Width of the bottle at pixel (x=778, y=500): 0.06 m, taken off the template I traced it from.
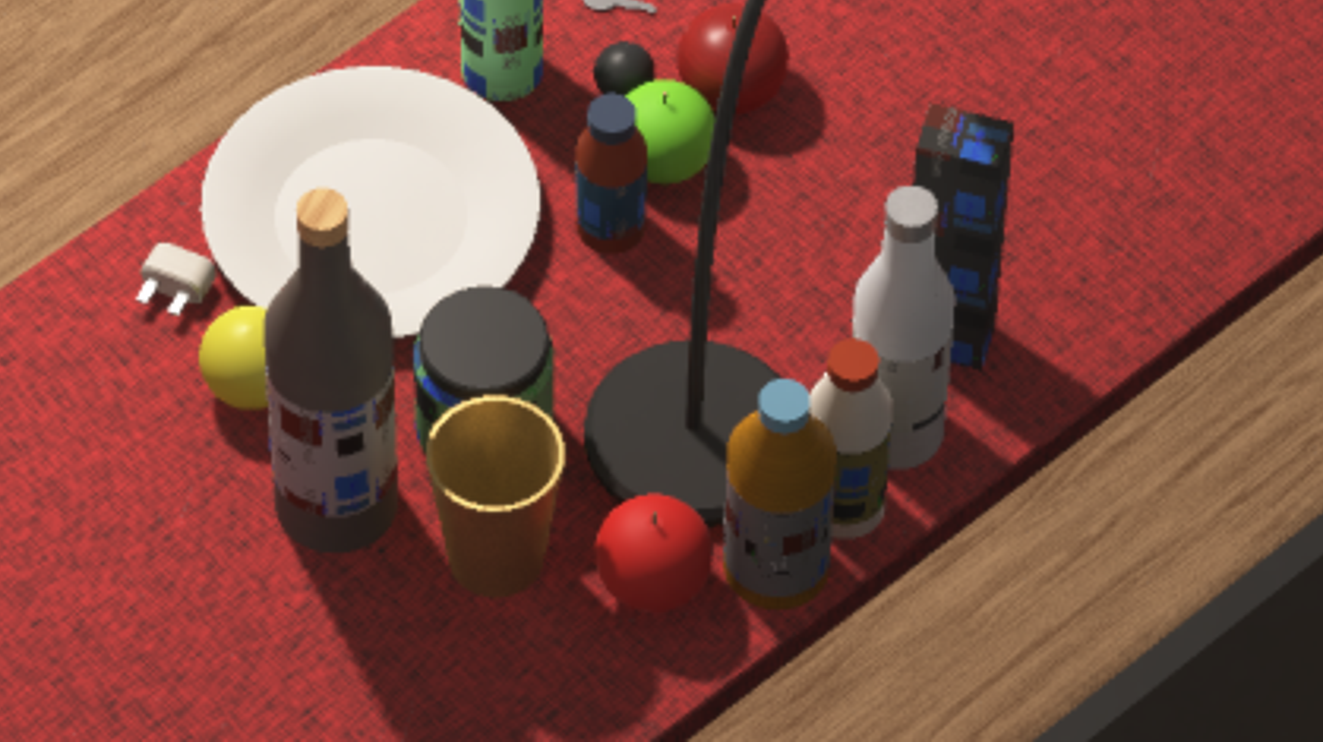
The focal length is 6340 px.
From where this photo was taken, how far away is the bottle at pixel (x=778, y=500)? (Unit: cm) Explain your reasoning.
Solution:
Real size = 6.0 cm (given)
Opposite edges: (729, 492), (833, 496)
Size in the image = √((833 - 729)² + (496 - 492)²) = 104 px
Depth = focal length · real size / size in the image = 6340 · 6.0 / 104 = 365.8 cm
